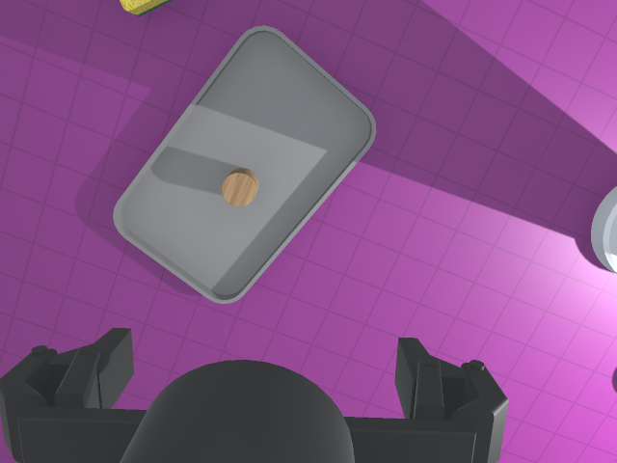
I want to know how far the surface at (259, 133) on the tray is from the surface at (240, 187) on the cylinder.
Somewhere around 0.047 m.
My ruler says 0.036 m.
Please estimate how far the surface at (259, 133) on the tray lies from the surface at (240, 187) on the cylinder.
I get 0.036 m.
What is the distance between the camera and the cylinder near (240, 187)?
It's 0.278 m away.
